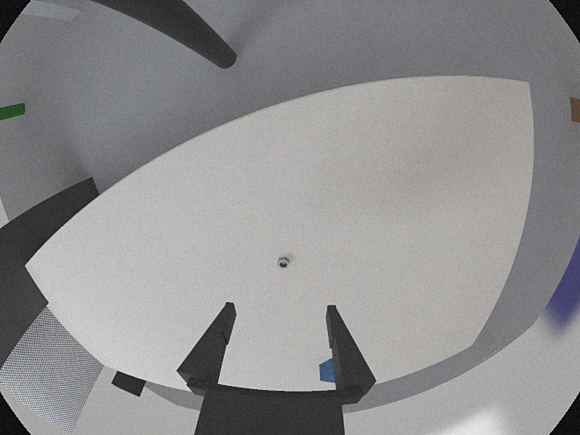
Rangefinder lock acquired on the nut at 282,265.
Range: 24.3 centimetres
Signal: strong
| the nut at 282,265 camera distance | 24.3 centimetres |
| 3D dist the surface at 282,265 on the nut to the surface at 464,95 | 29.7 centimetres |
